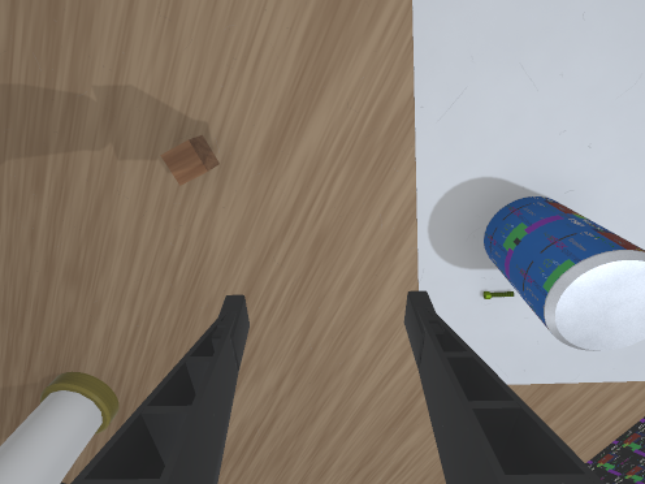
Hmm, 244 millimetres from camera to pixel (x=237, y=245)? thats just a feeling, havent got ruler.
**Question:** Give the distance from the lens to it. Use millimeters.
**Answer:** 333

